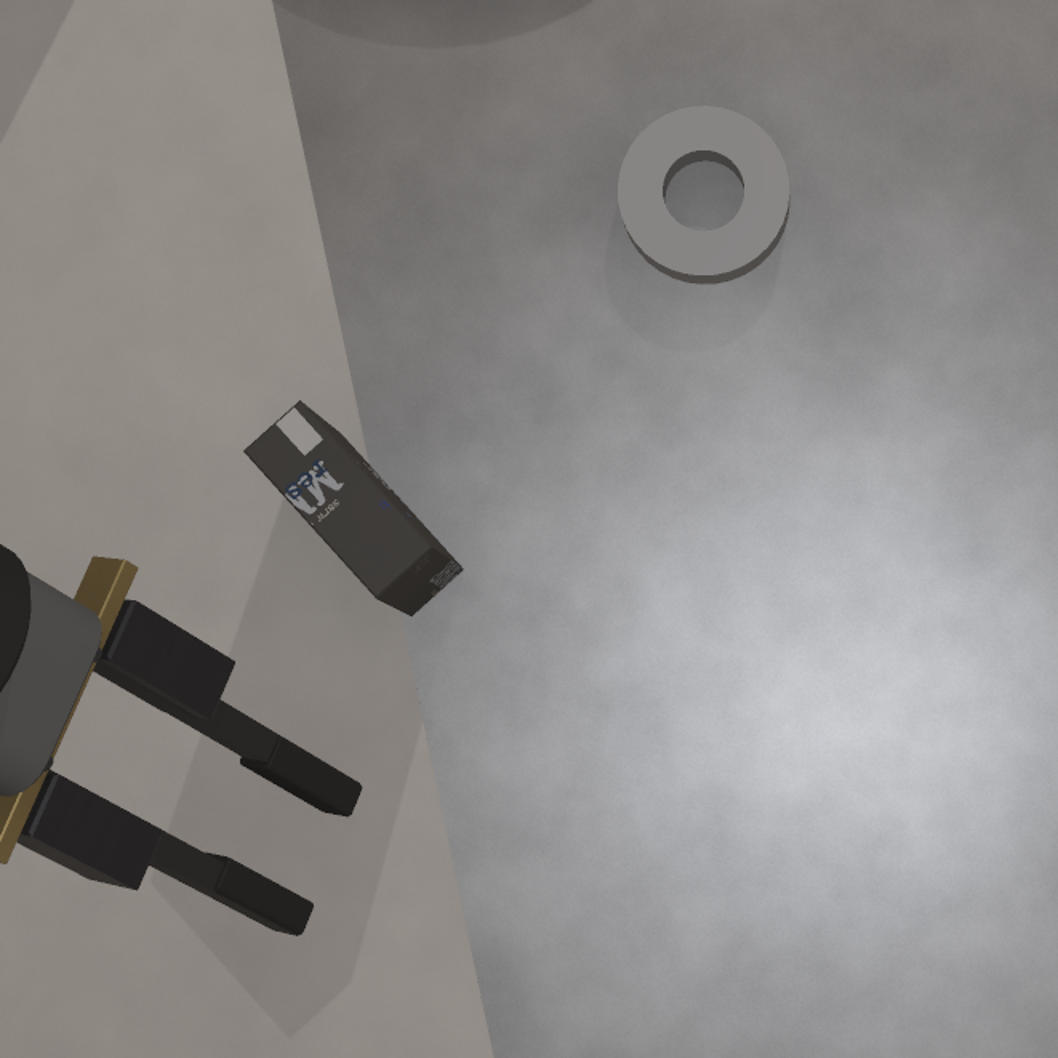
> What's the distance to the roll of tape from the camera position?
That's 1133 mm.
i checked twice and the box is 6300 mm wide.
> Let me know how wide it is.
That 6300 mm doesn't fit this picture. I'd estimate 31 mm.
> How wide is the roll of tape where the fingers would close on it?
That'd be about 66 mm.
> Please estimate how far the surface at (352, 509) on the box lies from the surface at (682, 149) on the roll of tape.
Roughly 203 mm.
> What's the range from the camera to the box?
Its depth is about 1048 mm.
